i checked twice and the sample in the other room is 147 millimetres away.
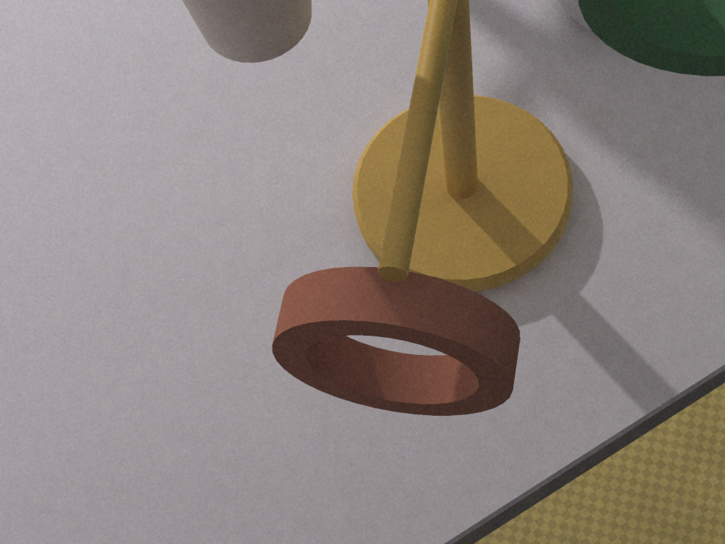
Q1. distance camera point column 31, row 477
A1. 714 millimetres

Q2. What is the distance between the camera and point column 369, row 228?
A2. 743 millimetres

